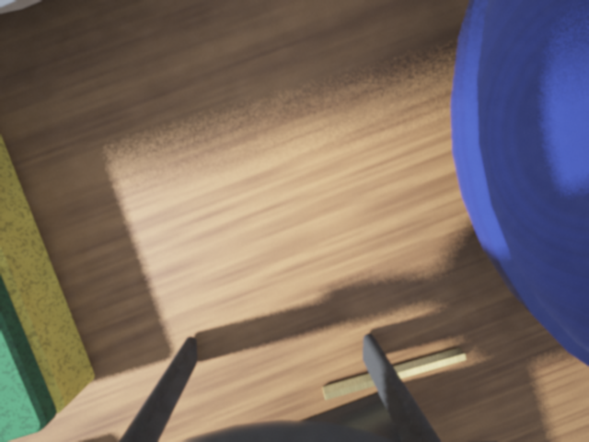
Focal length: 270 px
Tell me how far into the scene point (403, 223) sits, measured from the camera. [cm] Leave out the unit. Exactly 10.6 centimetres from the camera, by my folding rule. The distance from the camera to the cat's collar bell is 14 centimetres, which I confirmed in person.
10.6
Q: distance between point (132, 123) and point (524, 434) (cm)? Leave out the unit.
20.5
